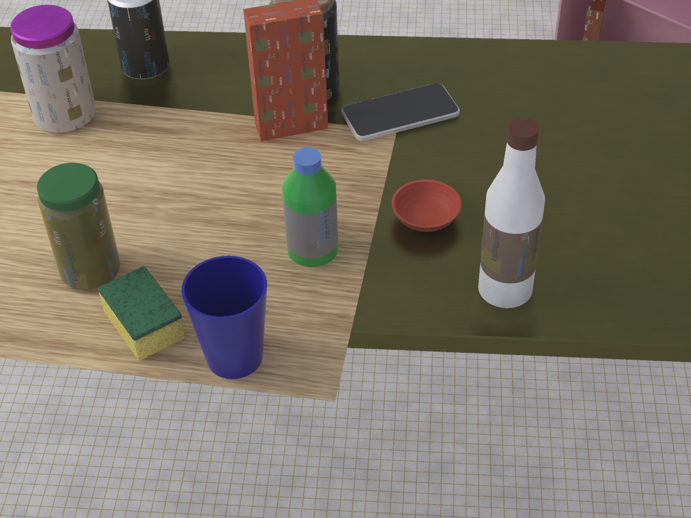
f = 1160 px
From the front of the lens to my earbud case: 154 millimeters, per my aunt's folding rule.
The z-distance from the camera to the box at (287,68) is 1401 millimeters.
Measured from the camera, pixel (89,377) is 2338 millimeters away.
